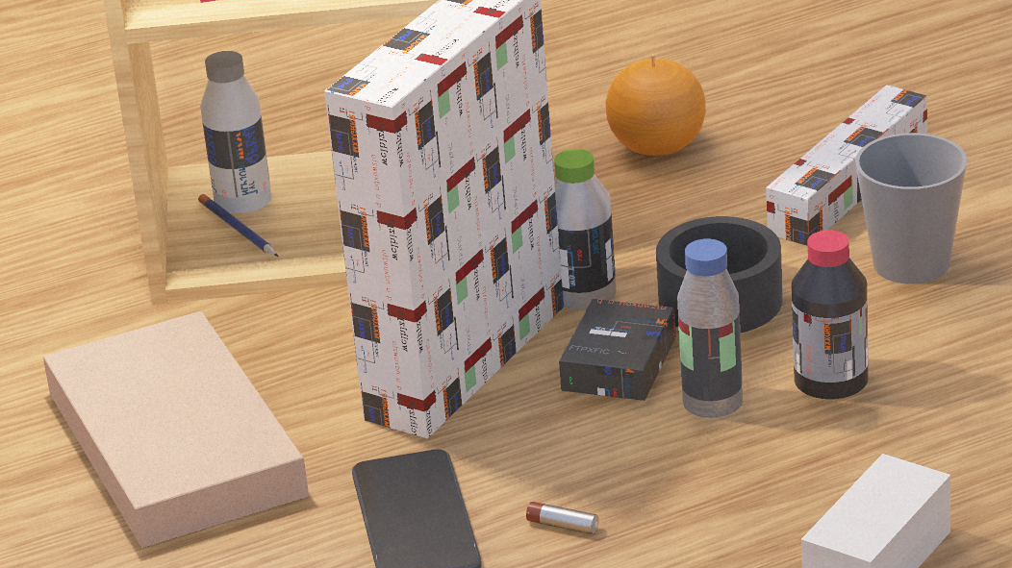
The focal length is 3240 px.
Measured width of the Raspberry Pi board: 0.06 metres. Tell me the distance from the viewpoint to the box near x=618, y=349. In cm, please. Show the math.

Actual size ≈ 7.5 cm
Opposite edges: (569, 343), (667, 355)
Size in the image = √((667 − 569)² + (355 − 343)²) = 99 px
Depth = focal length × actual size ÷ size in the image = 3240 × 7.5 ÷ 99 = 245.5 cm
